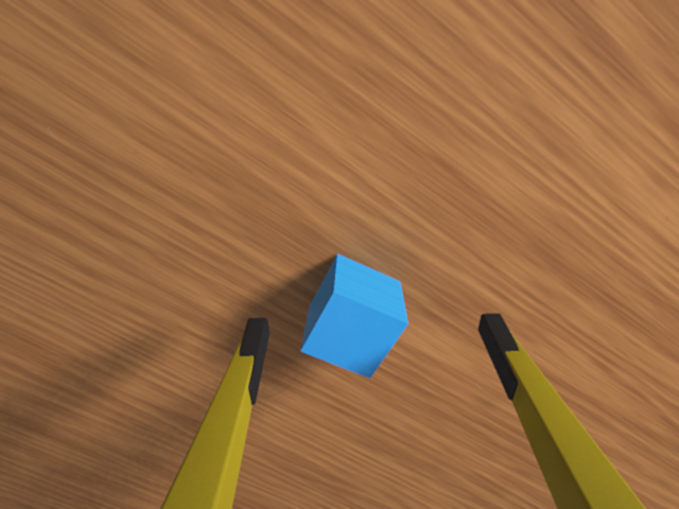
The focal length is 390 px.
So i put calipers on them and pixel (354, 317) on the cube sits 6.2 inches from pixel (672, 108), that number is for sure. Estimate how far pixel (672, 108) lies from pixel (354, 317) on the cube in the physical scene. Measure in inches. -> 6.2 inches
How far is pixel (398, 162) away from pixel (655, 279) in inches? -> 5.7 inches
